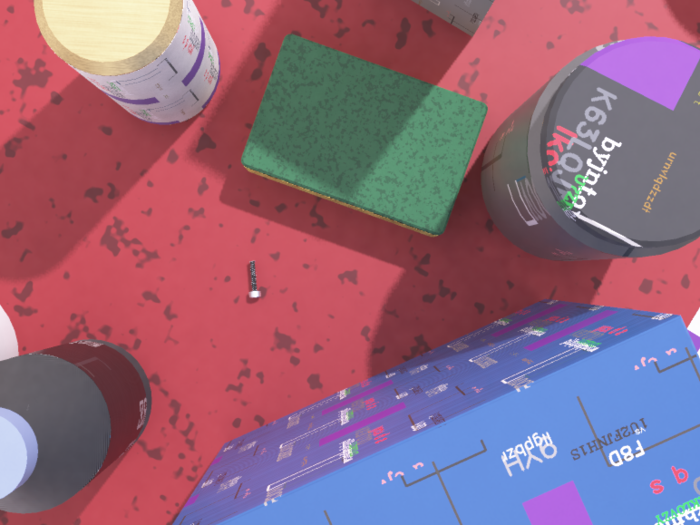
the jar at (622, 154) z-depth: 36.5 centimeters
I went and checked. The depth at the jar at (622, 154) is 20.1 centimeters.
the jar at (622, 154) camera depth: 20.1 centimeters
